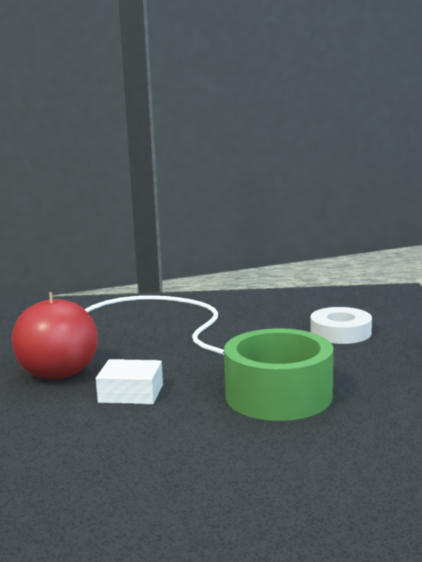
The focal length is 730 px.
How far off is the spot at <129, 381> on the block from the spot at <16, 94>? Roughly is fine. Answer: 109in
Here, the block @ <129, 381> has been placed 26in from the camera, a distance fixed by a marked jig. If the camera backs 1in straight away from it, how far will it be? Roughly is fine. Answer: 27in
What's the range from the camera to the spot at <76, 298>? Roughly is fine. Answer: 39in
